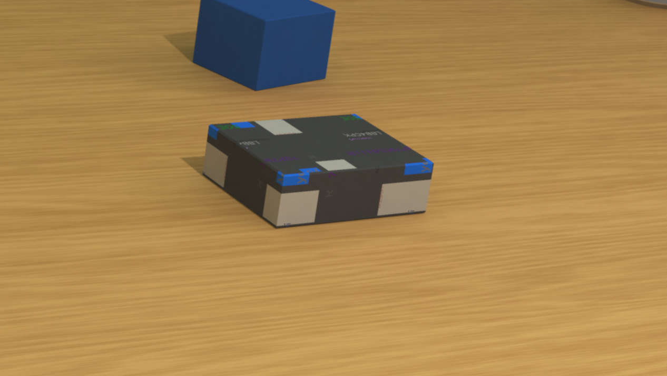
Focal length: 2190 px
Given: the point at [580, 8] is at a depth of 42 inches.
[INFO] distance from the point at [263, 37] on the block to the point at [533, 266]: 7 inches
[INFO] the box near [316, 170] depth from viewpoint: 29 inches
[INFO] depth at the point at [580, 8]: 42 inches
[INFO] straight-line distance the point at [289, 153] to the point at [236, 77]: 5 inches
